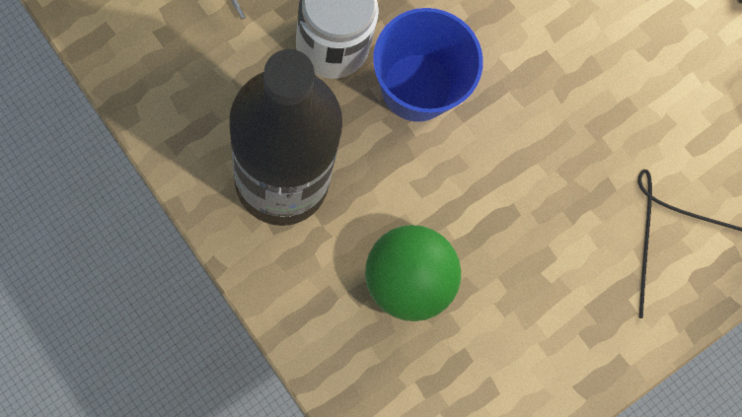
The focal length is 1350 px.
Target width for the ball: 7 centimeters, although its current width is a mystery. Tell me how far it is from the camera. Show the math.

Actual size ≈ 7.0 cm
Endpoints: (379, 239), (446, 306)
Size in the image = √((446 − 379)² + (306 − 239)²) = 95 px
Depth = focal length × actual size / size in the image = 1350 × 7.0 / 95 = 99.5 cm
